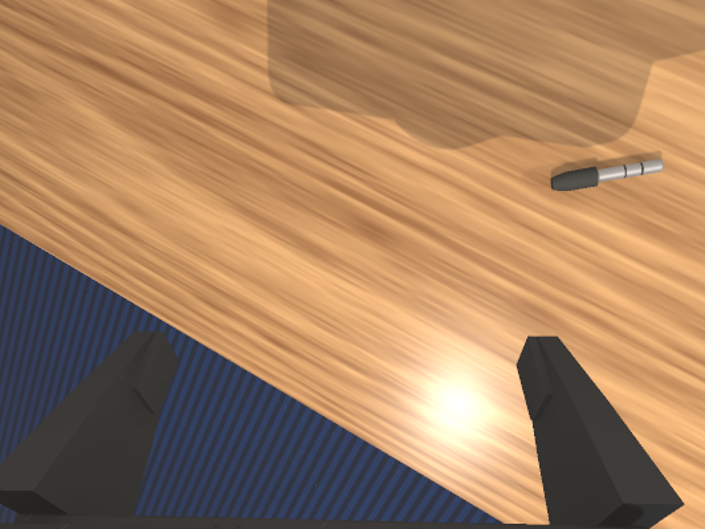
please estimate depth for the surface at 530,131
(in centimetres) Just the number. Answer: 23
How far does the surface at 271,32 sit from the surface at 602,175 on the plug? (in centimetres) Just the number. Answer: 20.3
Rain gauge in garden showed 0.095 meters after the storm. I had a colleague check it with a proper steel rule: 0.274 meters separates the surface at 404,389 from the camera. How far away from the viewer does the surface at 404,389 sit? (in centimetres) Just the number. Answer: 27.4
